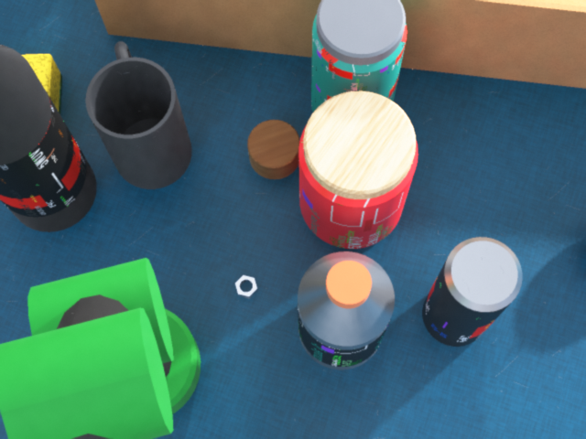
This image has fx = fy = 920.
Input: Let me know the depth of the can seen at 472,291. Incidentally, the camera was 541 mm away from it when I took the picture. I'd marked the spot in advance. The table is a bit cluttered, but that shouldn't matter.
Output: According to the information above, 541 mm.
